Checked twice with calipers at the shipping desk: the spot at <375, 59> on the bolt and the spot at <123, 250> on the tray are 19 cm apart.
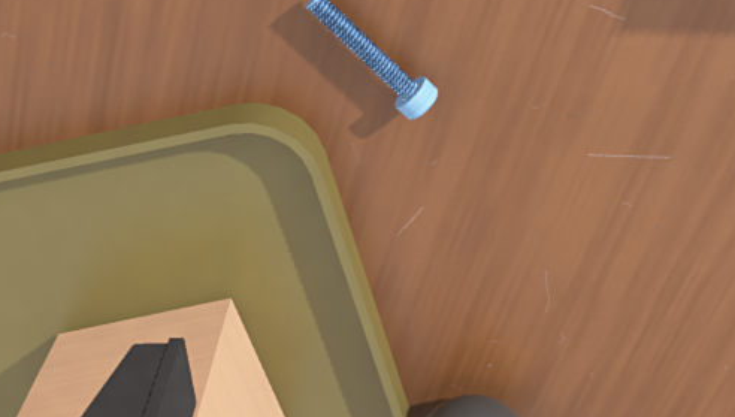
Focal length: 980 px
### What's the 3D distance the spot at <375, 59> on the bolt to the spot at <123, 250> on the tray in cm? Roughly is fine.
19 cm.

